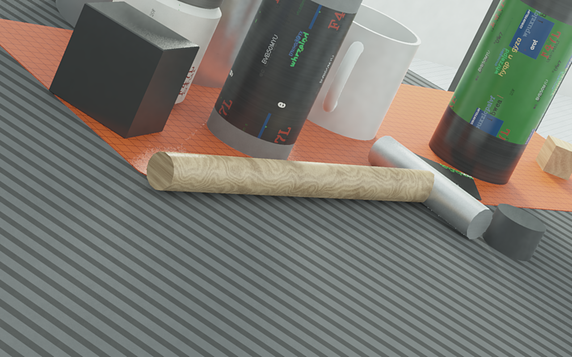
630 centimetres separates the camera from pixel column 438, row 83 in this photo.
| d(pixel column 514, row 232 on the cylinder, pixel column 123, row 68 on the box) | 44.7 centimetres. |
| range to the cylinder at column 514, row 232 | 167.7 centimetres. |
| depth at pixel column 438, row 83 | 630 centimetres. |
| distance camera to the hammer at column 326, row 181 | 156.4 centimetres. |
